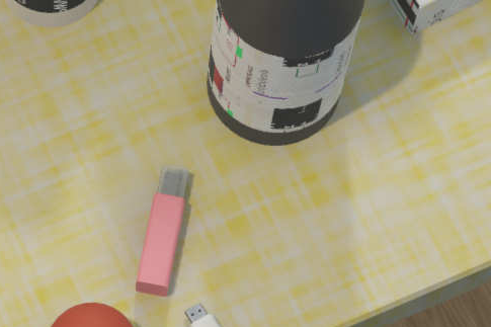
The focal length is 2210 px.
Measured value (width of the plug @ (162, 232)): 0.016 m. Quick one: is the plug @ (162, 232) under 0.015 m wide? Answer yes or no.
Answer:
no
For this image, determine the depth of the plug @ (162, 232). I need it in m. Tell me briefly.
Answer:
The depth is 1.125 m.
